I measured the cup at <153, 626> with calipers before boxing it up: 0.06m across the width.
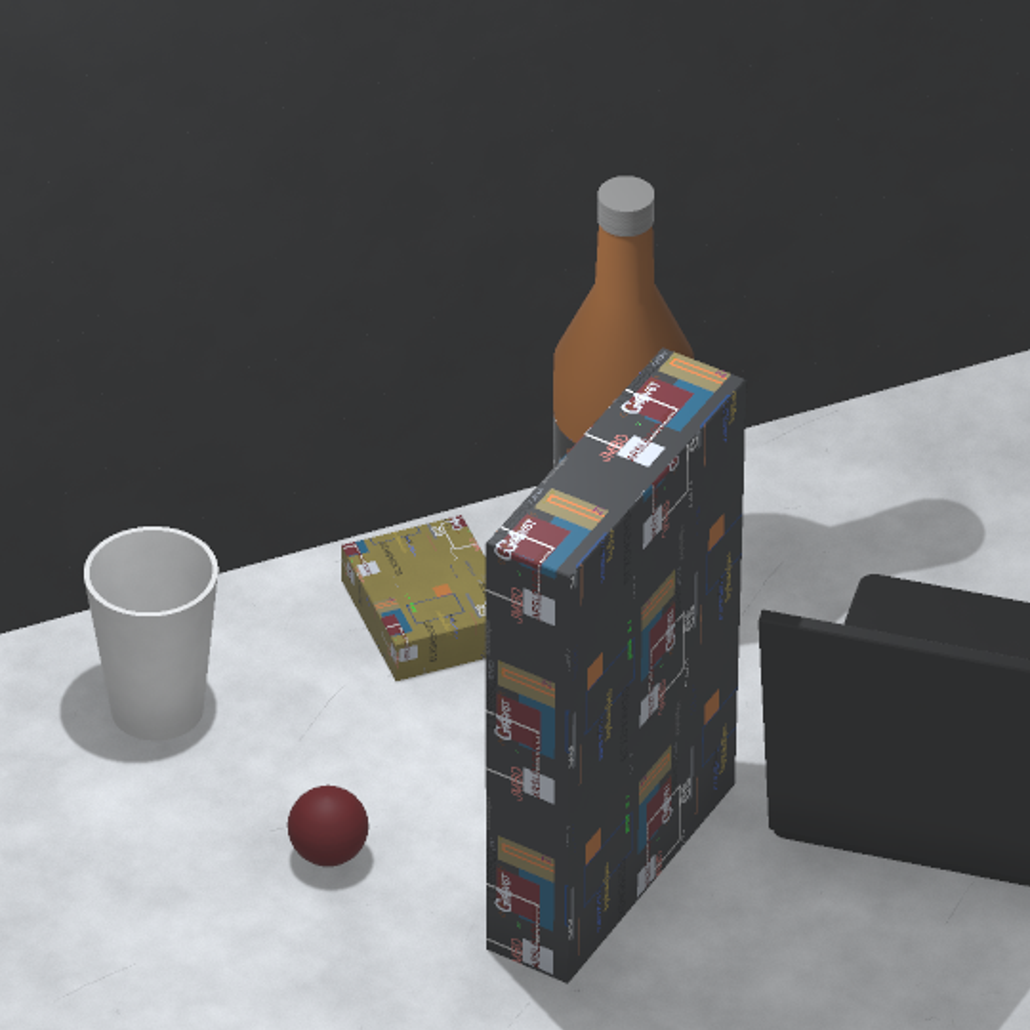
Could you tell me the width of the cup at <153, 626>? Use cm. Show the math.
Actual size = 6.0 cm (from the question)
There's nothing to calculate: the width is 6.0 cm.
